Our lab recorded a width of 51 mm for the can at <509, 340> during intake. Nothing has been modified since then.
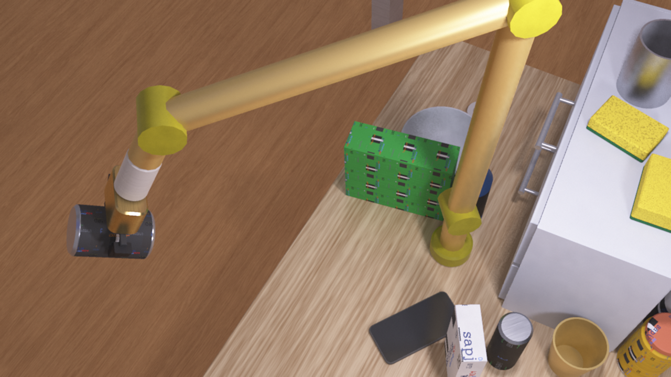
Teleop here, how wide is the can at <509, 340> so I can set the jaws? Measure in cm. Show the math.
Real span ~ 5.1 cm (your figure)
Answer: 5.1 cm
